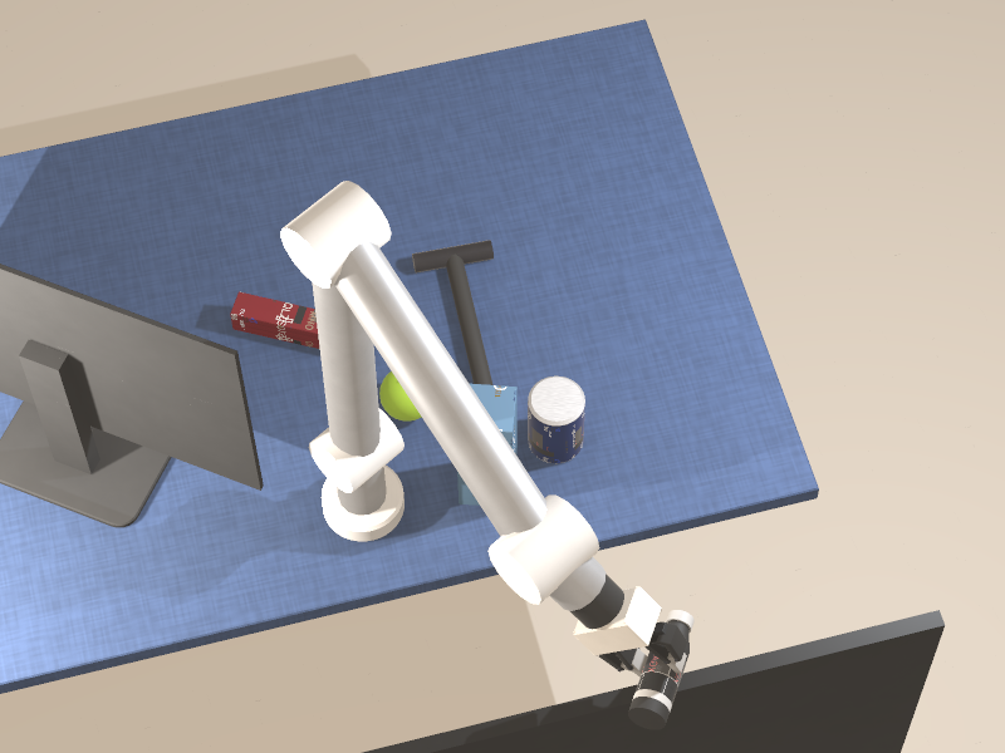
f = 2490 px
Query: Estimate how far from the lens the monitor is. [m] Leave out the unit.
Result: 3.12
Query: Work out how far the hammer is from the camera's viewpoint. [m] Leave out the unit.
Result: 3.39
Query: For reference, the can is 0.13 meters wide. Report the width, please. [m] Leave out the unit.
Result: 0.13
